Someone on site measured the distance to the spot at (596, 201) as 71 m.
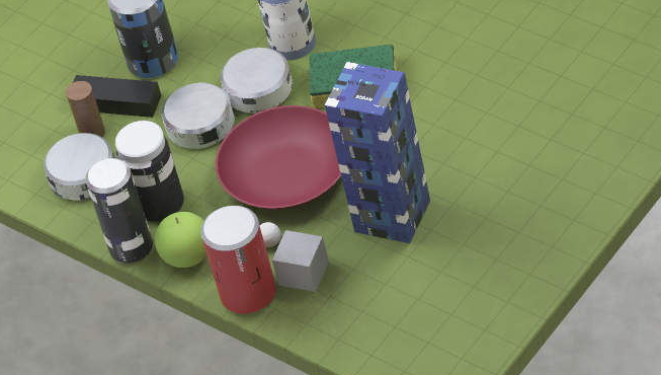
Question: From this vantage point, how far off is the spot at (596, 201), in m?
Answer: About 3.24 m, going by the photo. Is 71 m a typo?

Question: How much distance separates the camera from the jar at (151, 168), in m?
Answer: 3.26 m

